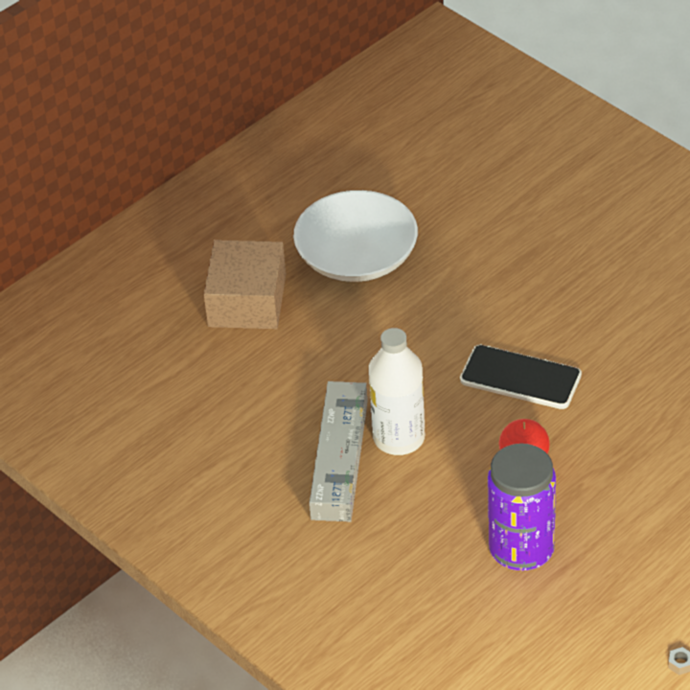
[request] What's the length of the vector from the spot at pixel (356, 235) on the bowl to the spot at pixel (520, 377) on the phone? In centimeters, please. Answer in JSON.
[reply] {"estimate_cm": 34}
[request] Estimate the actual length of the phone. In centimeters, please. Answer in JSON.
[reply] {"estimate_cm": 14}
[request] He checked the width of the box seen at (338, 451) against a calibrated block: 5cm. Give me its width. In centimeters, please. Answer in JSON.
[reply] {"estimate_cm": 5}
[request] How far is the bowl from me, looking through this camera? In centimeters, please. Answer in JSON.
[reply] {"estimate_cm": 319}
